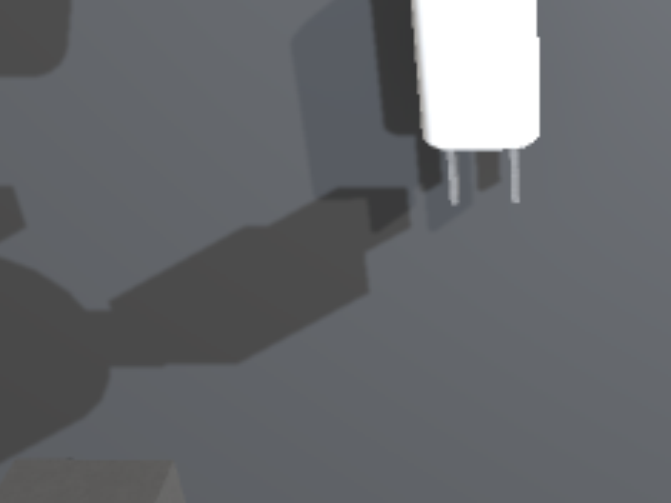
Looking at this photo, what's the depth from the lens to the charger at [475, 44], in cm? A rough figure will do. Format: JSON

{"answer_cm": 18}

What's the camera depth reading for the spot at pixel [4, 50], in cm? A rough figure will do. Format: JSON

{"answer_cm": 22}

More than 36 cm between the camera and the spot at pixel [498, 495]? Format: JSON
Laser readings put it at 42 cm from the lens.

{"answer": true}

